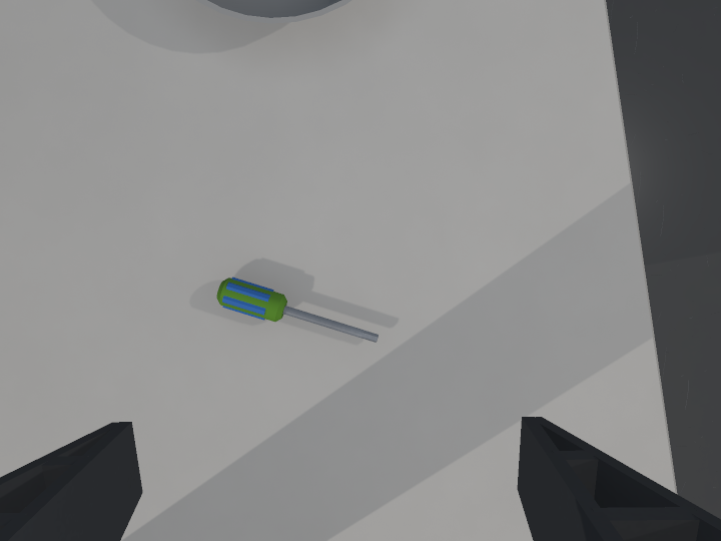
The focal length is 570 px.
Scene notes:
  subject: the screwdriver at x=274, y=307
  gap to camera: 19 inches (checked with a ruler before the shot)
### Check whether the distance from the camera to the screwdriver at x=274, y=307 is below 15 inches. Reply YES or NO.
NO

